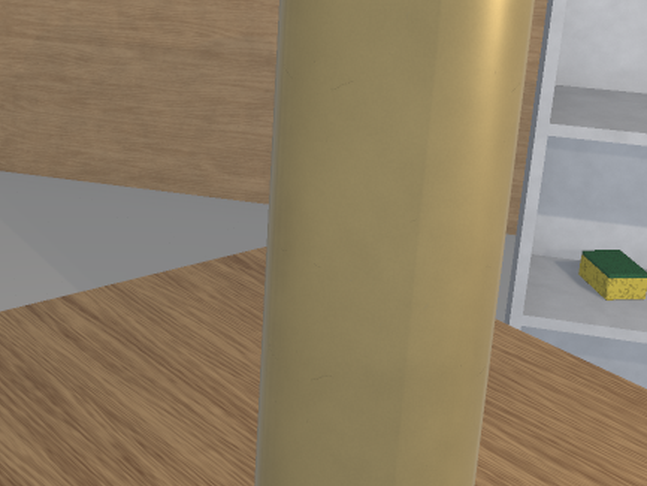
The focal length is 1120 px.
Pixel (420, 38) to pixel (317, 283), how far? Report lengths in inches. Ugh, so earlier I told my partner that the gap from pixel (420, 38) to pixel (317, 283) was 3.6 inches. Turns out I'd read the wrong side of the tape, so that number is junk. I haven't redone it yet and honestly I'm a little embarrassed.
3.5 inches
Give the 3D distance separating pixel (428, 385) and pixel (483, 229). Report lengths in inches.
2.2 inches
